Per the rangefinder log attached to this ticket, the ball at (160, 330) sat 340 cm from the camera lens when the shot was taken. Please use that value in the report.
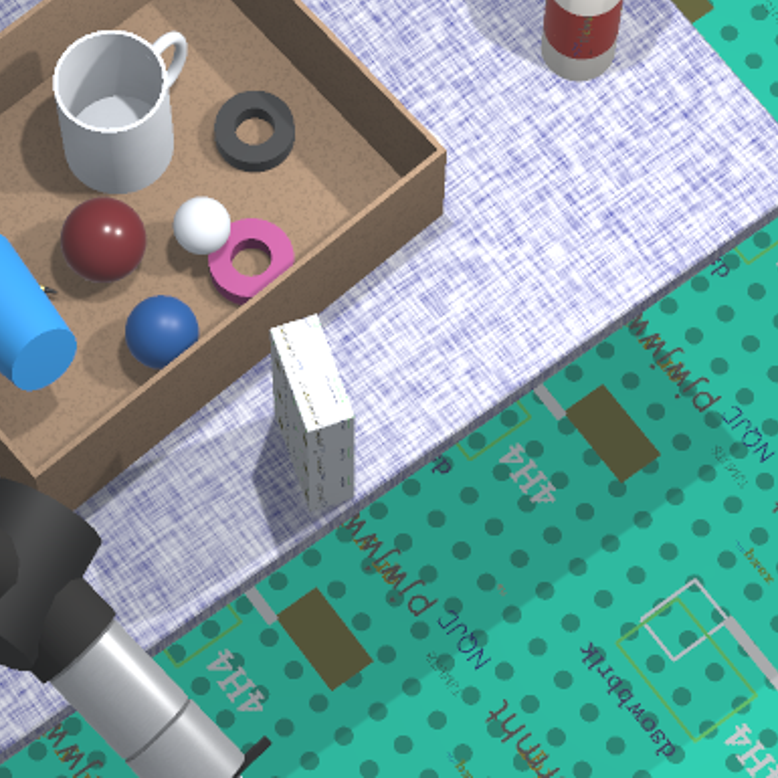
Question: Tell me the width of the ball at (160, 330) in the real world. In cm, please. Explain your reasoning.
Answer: Depth ≈ 340.0 cm, as given
Edge pixels: (132, 351), (187, 306)
Apparent size = sqrt((187 - 132)^2 + (351 - 306)^2) = 71 px
Focal length ≈ 3540 px
Real size = depth * apparent size / focal length = 340.0 * 71 / 3540 = 6.8 cm
